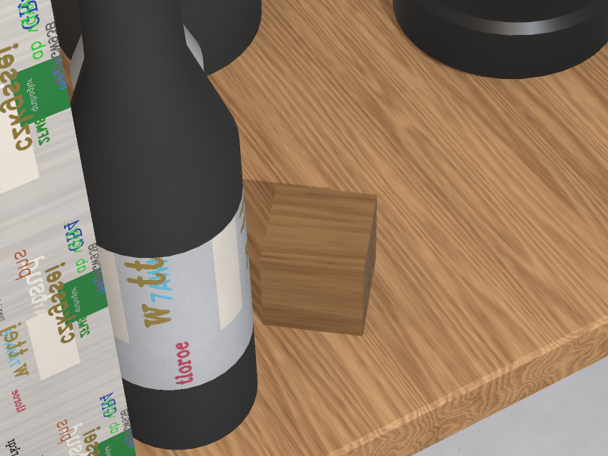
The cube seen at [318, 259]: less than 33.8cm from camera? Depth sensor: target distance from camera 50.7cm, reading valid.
No
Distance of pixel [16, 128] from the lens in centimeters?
Roughly 33.7cm
